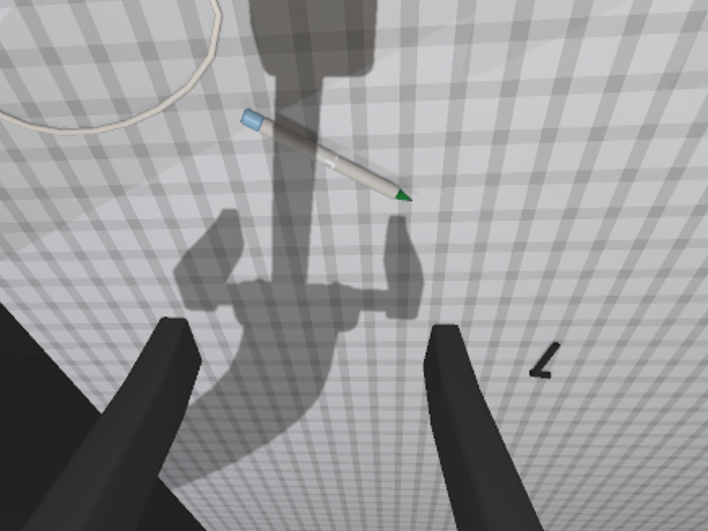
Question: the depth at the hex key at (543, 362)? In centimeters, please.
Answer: 29.1 cm

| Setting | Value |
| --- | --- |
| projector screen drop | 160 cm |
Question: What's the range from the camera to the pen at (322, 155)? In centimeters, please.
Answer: 19.4 cm

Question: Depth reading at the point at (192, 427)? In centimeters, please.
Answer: 38.3 cm

